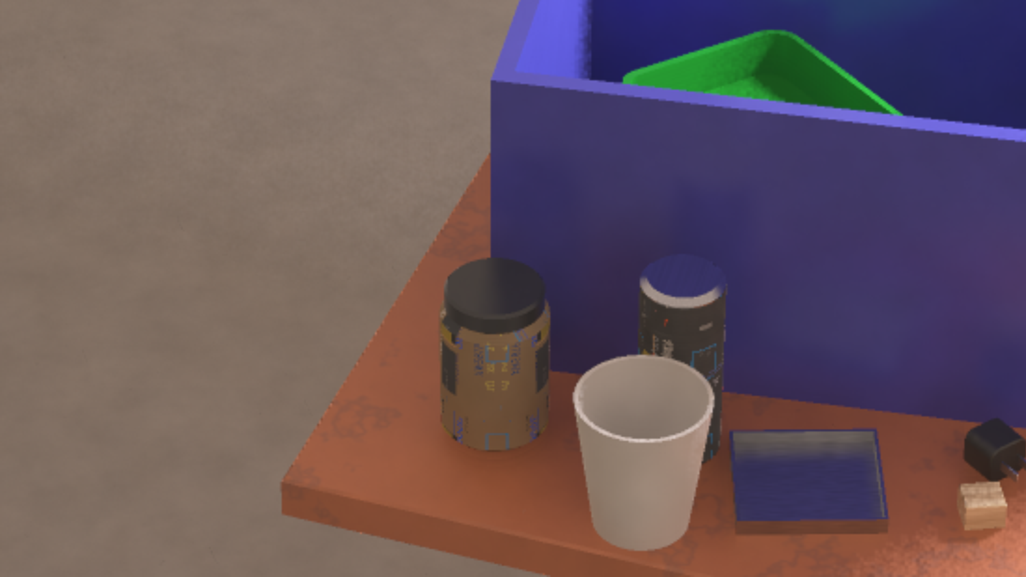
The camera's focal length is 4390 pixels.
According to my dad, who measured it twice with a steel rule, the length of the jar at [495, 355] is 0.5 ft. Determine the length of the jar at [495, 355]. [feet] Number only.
0.5
